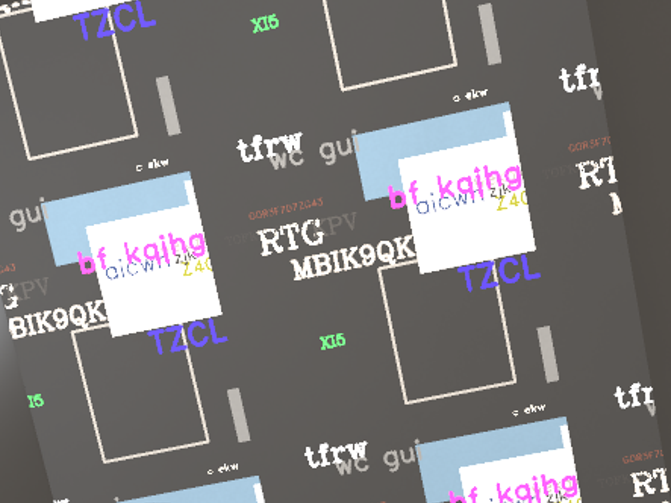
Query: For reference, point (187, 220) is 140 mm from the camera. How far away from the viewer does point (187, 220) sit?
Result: I'll go with the given 140 mm.
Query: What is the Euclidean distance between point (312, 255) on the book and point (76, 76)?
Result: Straight line: 70 mm.
